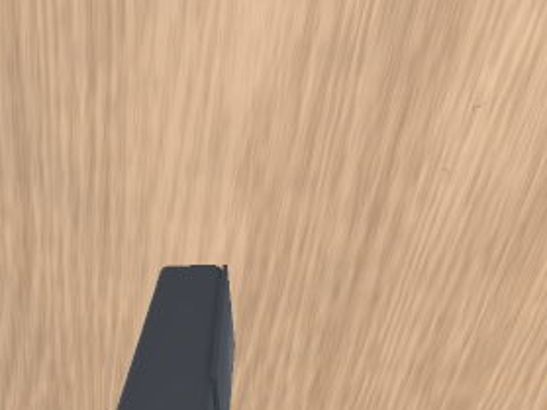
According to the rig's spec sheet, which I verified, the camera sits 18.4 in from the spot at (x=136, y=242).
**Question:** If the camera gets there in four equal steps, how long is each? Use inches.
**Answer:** 4.6

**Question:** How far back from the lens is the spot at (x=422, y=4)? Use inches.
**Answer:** 15

